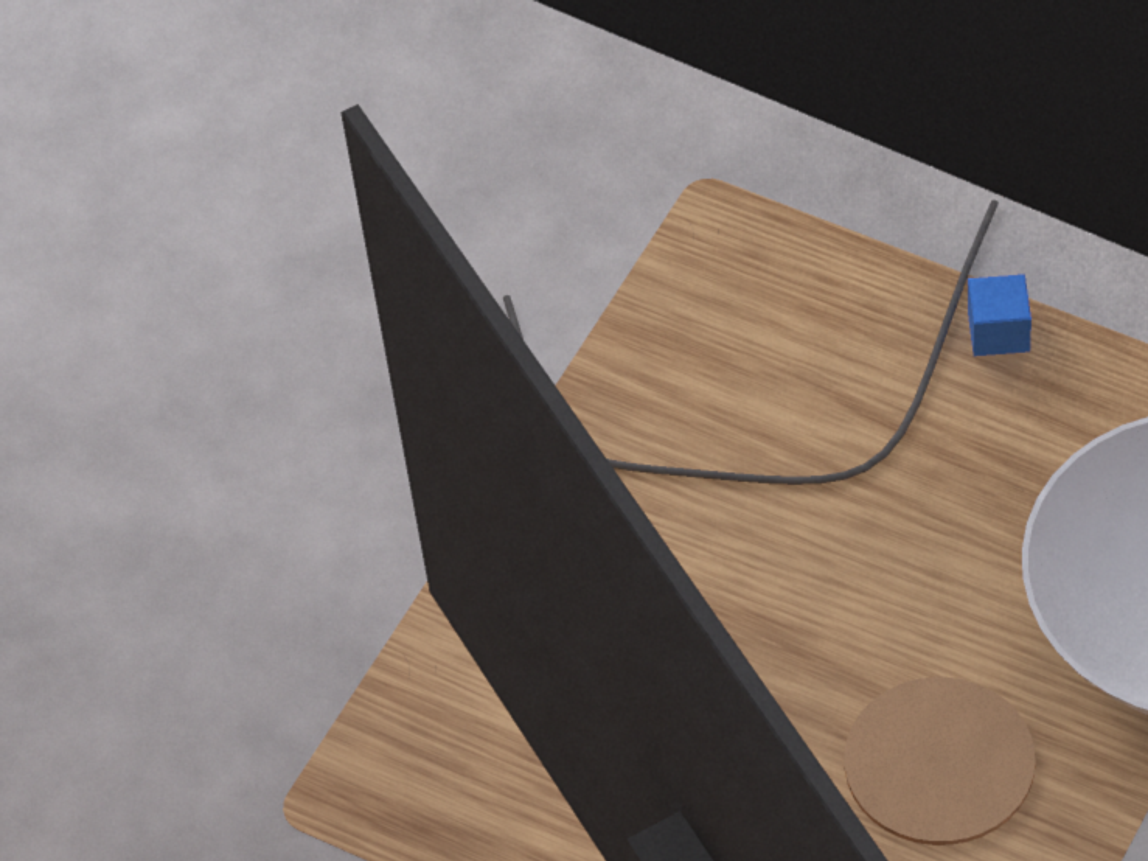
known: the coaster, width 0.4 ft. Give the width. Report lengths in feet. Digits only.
0.4
